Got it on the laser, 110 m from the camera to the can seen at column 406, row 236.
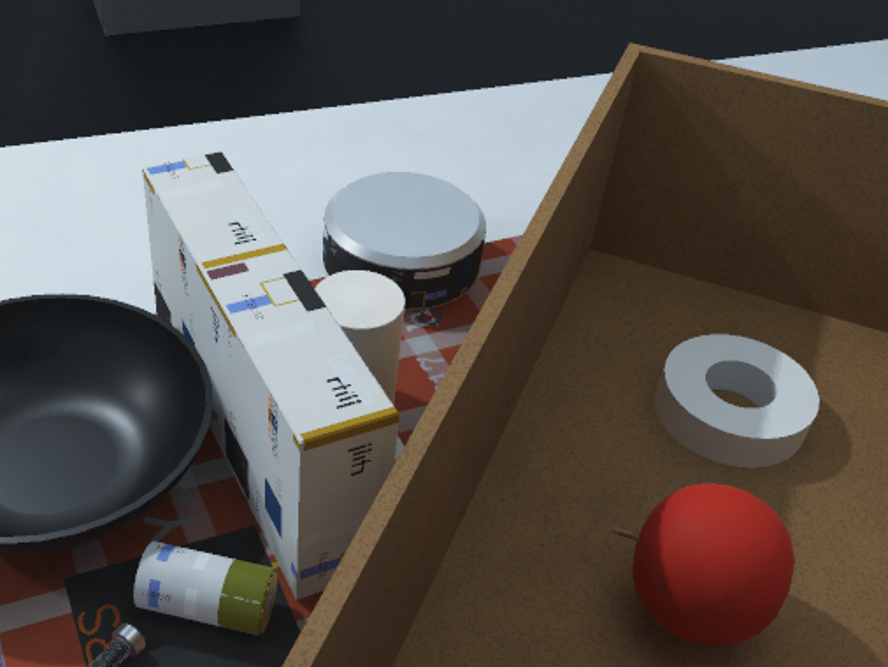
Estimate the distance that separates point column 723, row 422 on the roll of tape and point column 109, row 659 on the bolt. Around 0.28 m.
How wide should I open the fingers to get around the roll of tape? Around 0.07 m.
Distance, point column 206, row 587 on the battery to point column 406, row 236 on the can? Around 0.23 m.
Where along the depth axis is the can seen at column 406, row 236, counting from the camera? That 110 m doesn't fit this picture. I'd estimate 0.54 m.
